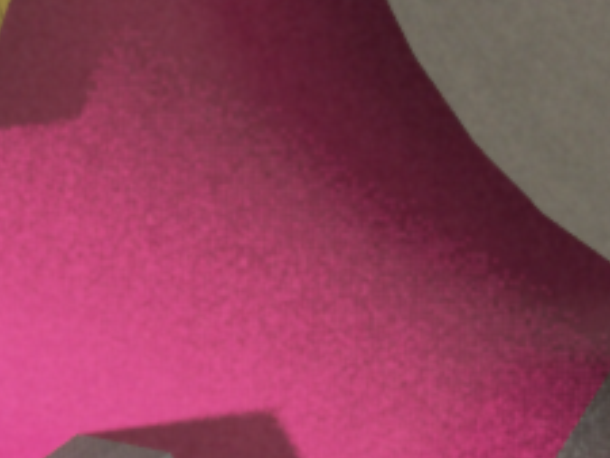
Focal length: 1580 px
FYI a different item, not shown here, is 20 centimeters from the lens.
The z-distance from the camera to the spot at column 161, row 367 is 21 centimeters.
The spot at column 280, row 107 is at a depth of 22 centimeters.
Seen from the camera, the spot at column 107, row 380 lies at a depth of 20 centimeters.
